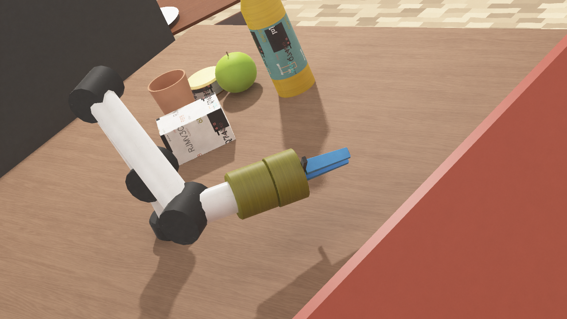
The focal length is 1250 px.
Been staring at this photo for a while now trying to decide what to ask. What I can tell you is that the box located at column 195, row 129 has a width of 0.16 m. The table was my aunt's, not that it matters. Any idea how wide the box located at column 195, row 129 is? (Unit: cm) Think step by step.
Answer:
True size ≈ 16.0 cm (as stated)
So the width is 16.0 cm.
